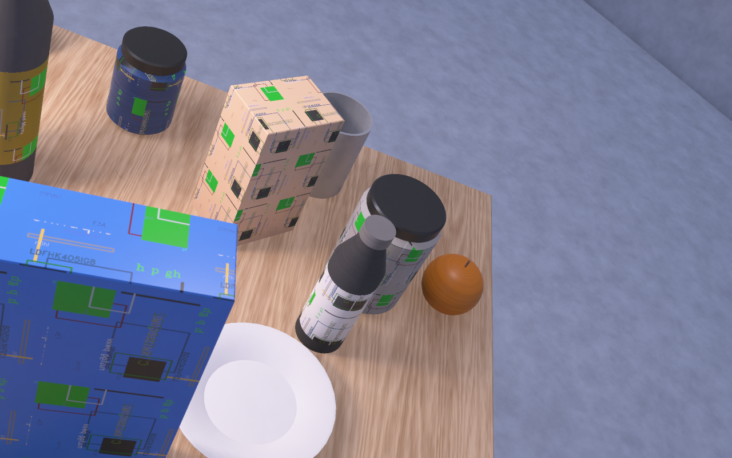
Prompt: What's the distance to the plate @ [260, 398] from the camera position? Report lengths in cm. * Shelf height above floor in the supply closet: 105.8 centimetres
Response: 72.6 centimetres.

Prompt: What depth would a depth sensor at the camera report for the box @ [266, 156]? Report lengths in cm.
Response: 74.6 centimetres.

